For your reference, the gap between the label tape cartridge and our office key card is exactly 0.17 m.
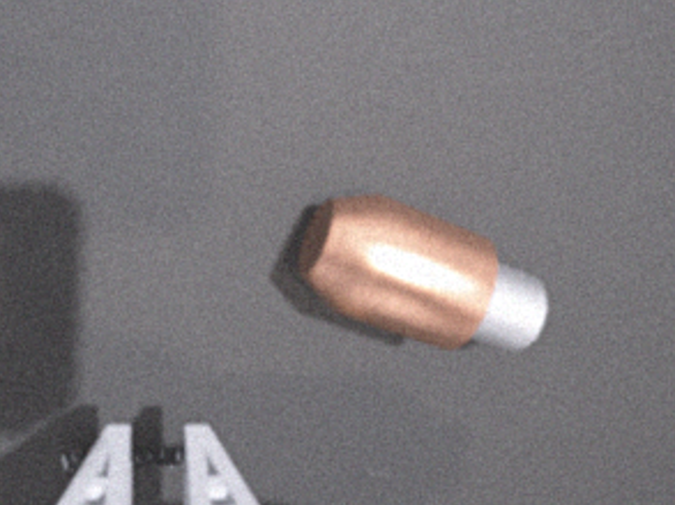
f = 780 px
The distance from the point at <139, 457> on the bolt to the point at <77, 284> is 0.034 m.
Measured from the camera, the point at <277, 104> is 0.12 m away.
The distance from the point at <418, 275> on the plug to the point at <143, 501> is 0.07 m.
